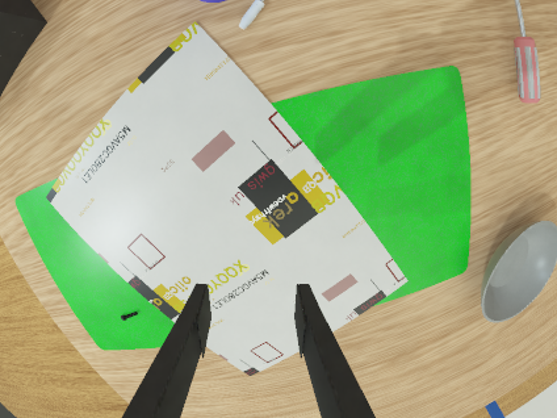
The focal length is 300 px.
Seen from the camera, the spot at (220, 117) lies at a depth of 8 inches.
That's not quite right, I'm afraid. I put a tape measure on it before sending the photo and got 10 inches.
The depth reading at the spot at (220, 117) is 10 inches.
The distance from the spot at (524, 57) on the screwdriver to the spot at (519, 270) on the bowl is 12 inches.
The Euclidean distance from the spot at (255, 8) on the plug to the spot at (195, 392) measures 21 inches.
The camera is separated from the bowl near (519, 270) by 14 inches.
